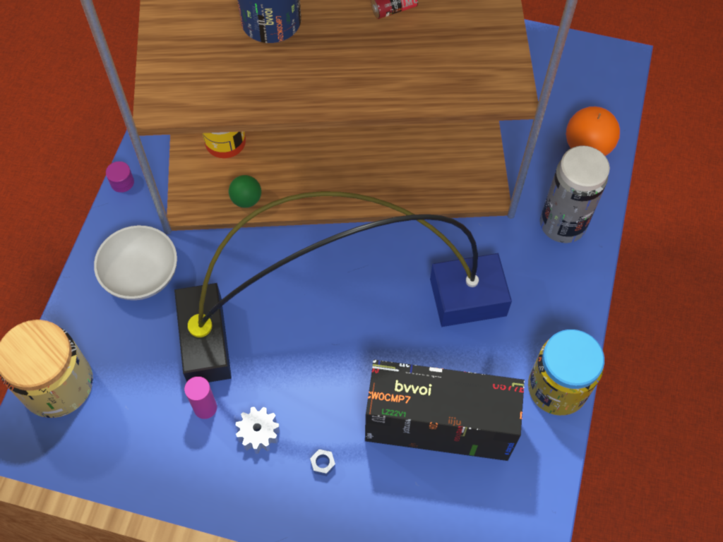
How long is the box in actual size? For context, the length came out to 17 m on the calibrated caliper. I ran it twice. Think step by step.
17 m can't be right, so I'll go by the picture.
Distance from the camera: about 105.3 cm
Edge pixels: (368, 400), (521, 420)
Span in pixels = sqrt((521 - 368)^2 + (420 - 400)^2) = 154 px
Focal length: about 960 px
Actual span = distance from the camera * span in pixels / focal length = 105.3 * 154 / 960 = 16.9 cm
